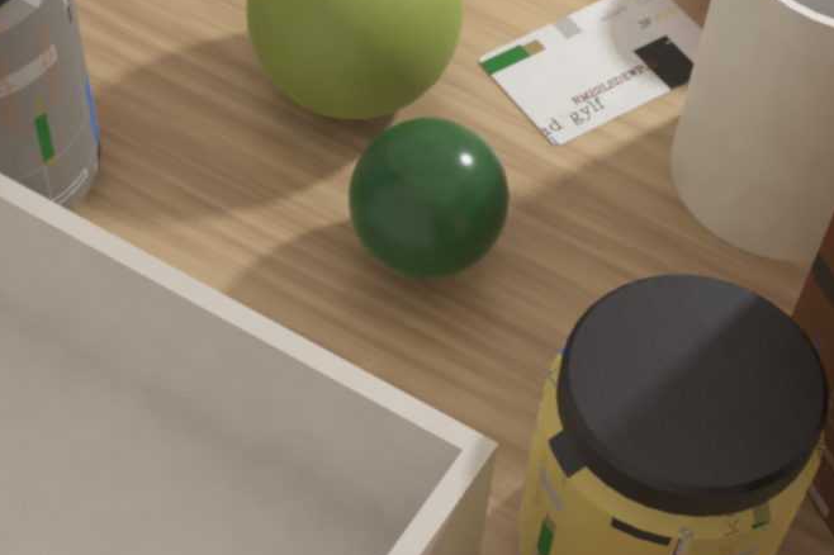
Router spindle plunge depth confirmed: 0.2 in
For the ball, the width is 2.2 in.
